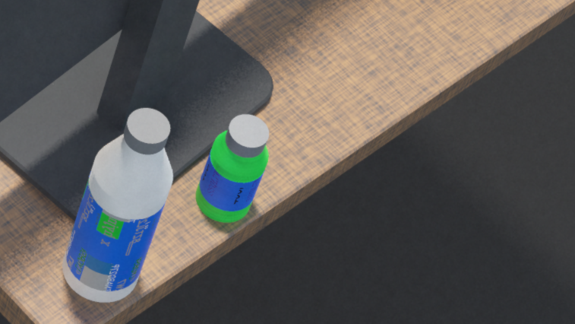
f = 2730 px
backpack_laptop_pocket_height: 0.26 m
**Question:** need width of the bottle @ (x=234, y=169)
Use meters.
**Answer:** About 0.04 m

